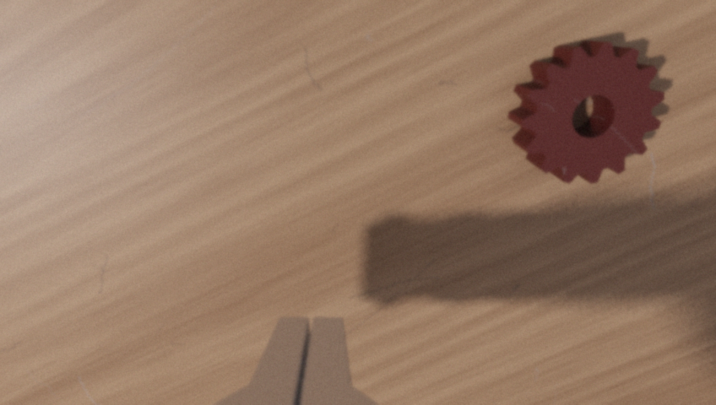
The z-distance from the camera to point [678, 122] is 10 centimetres.
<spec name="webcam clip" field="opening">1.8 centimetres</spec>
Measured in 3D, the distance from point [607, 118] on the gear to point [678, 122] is 2 centimetres.
